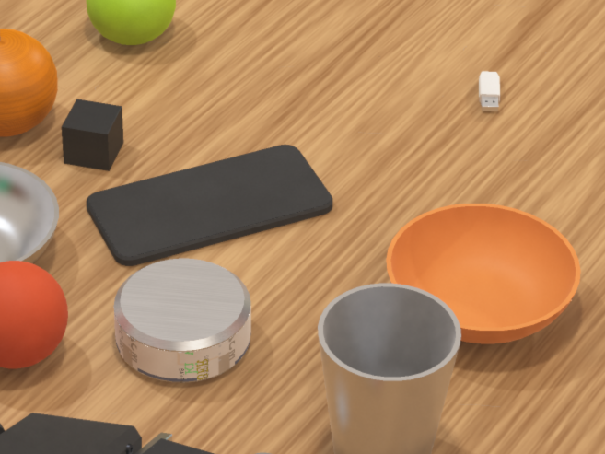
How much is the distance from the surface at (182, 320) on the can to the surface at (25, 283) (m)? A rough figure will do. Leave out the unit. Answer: 0.1
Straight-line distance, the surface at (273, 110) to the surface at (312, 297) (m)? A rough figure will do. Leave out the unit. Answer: 0.2
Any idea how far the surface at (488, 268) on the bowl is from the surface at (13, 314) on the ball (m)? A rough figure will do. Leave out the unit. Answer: 0.3
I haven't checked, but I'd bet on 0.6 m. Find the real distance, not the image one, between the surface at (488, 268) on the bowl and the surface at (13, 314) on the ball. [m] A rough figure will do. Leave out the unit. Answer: 0.3
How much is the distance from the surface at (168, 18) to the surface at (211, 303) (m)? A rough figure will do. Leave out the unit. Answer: 0.3
